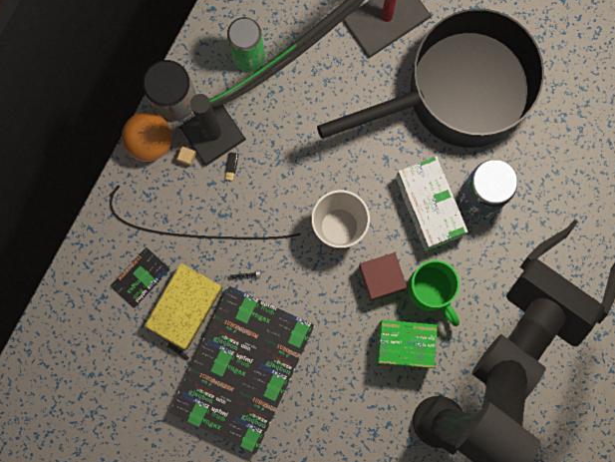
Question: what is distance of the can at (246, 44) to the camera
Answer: 1.77 m

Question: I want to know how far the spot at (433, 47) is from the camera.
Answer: 1.9 m

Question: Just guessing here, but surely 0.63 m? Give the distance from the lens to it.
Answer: 1.9 m

